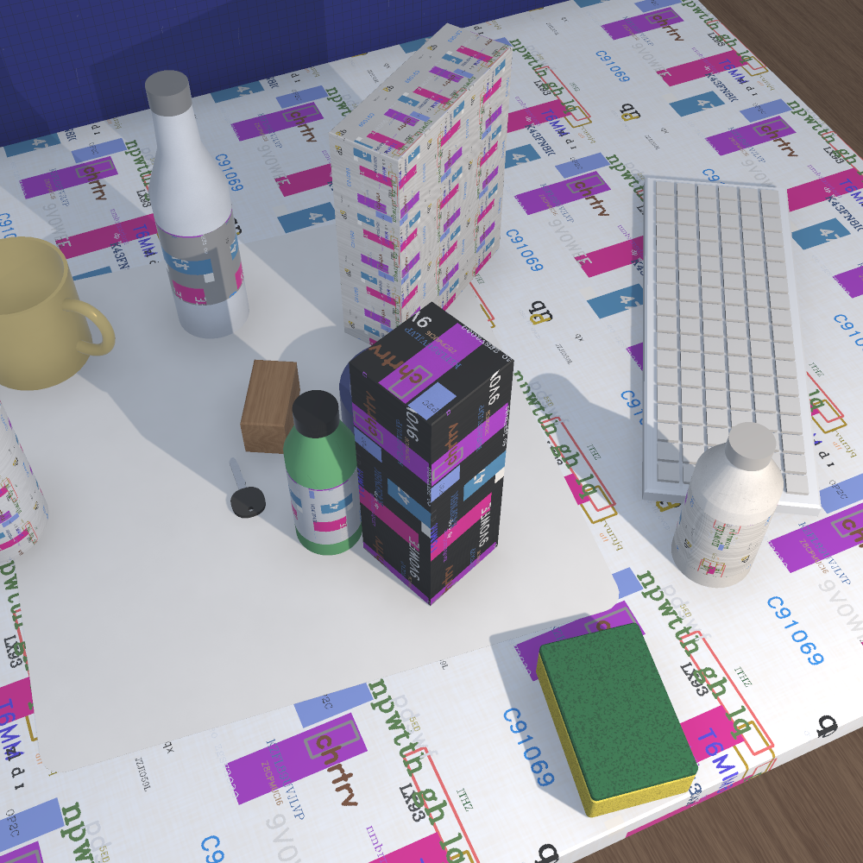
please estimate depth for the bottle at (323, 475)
Along the camera's viewing axis, the bottle at (323, 475) is 77.5 cm out.
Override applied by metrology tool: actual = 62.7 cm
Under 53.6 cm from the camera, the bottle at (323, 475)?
No
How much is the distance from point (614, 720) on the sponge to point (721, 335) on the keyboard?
The straight-line distance between point (614, 720) on the sponge and point (721, 335) on the keyboard is 29.6 cm.
